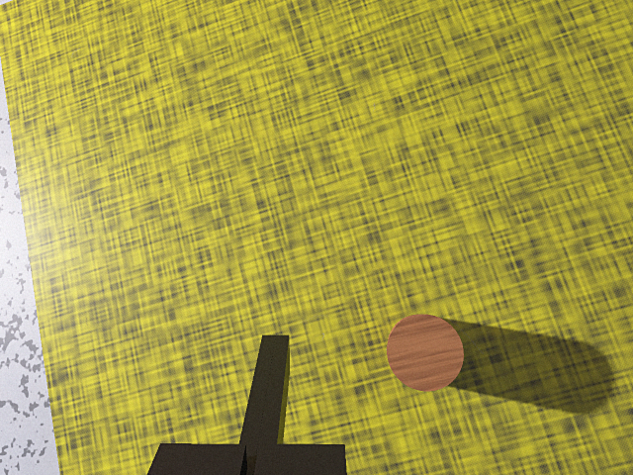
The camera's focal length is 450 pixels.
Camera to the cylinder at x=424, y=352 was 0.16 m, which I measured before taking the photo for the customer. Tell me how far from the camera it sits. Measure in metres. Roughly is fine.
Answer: 0.16 m
